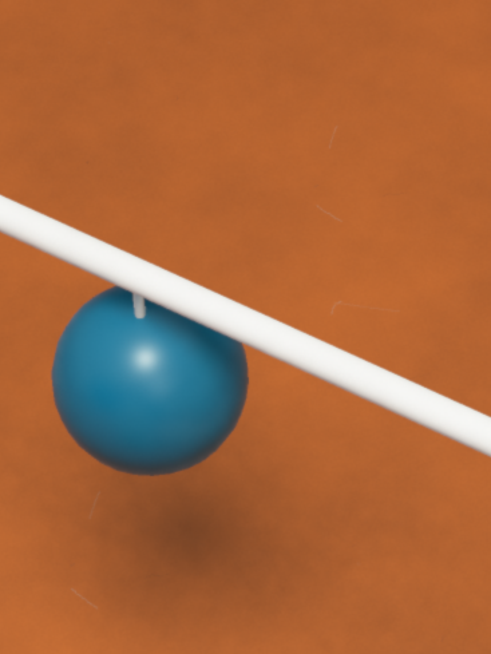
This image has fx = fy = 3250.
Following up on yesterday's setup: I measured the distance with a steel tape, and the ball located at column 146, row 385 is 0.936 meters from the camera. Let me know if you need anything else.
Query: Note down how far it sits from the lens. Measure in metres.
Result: 0.936 meters.
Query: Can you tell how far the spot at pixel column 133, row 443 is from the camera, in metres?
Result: Approx. 0.943 meters.
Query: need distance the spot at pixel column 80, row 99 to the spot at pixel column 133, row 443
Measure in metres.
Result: Approx. 0.318 meters.
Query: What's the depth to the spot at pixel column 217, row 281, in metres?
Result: Approx. 1.17 meters.
